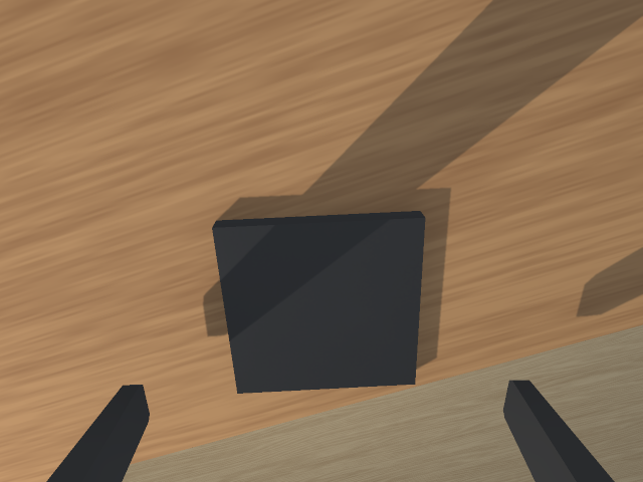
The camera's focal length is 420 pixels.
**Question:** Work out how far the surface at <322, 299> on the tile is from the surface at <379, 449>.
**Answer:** 143.8 cm

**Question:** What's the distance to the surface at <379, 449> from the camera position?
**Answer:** 138.2 cm

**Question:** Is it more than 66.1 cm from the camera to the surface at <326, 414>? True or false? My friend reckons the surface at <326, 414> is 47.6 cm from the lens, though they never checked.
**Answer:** true

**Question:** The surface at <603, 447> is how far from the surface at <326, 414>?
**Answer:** 93.7 cm

